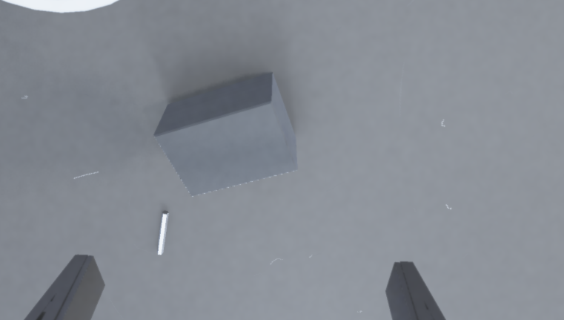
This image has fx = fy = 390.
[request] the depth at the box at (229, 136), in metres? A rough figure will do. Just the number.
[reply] 0.2
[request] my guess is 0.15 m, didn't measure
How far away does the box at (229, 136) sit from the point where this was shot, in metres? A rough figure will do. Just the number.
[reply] 0.2
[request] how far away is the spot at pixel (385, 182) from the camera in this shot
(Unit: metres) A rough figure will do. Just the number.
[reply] 0.27
